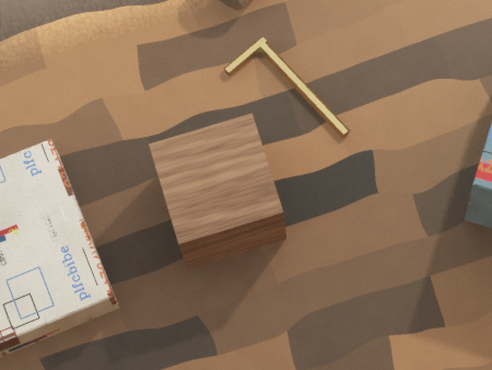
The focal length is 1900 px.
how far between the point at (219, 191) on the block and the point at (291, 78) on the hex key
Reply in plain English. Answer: approx 0.089 m
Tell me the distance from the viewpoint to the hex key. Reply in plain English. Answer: Close to 0.942 m.
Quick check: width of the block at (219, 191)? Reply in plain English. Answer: roughly 0.05 m
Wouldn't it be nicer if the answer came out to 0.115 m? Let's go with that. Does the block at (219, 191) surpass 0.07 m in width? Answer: no
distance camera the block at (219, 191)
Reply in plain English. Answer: 0.877 m from the camera.
